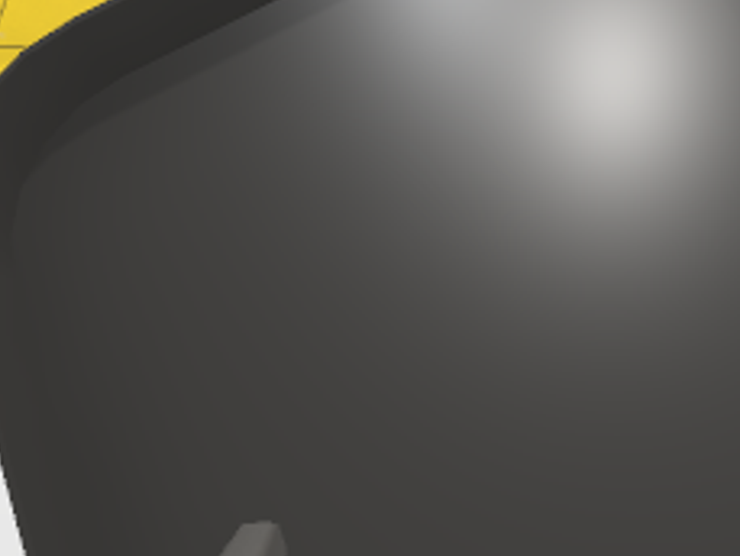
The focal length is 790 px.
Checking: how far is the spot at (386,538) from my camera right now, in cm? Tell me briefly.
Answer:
It's roughly 18.6 cm from the lens.
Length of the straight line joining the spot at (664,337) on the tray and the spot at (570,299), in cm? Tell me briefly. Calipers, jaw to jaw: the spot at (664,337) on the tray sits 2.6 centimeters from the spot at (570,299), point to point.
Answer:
It's 2.6 cm, as stated.
